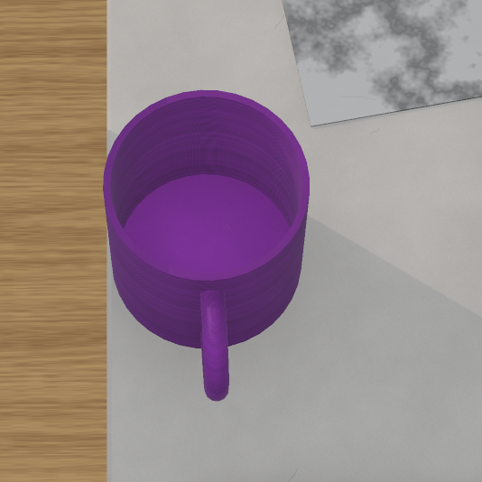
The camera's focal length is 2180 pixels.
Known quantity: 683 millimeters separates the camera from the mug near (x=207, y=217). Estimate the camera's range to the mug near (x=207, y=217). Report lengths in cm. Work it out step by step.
Depth ~ 68.3 cm (as stated)
Answer: 68.3 cm
